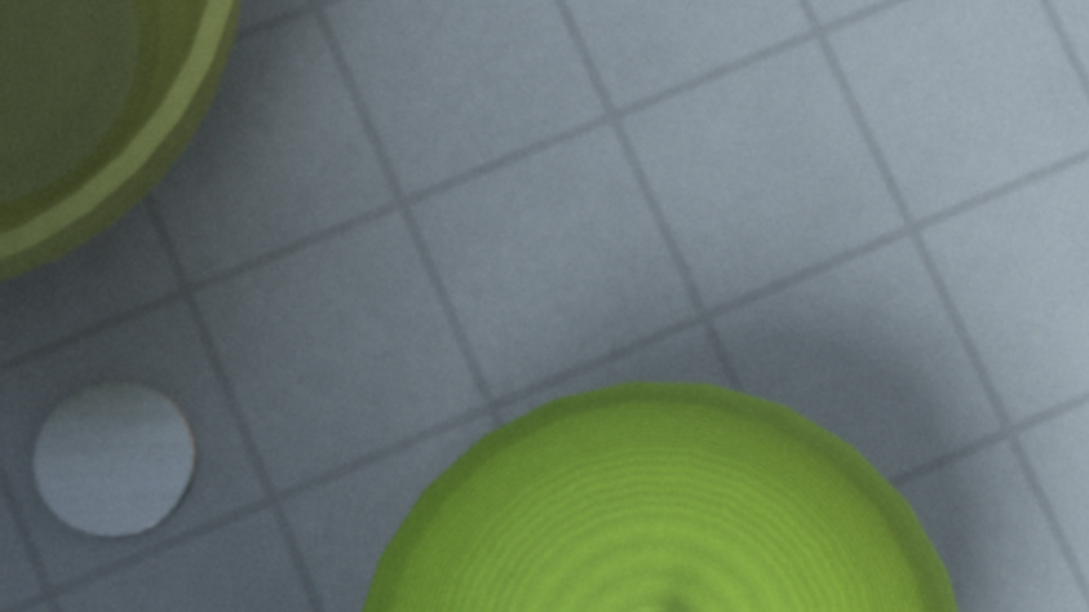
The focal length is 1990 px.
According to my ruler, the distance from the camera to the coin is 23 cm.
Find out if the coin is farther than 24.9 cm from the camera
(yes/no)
no
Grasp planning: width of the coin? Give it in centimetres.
1.8
